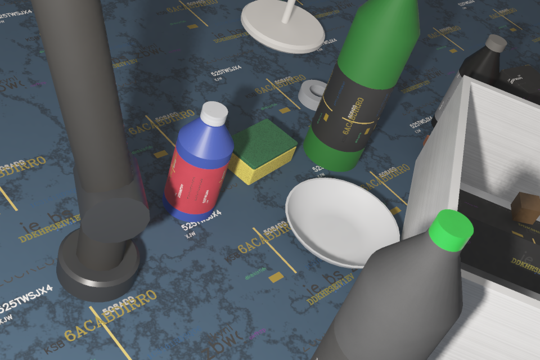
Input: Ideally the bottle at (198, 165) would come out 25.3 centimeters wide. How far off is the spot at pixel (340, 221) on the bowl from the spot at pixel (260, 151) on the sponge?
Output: 14.5 centimeters.
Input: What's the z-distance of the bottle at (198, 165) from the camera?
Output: 83.5 centimeters.
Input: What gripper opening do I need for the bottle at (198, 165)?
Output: 6.7 centimeters.
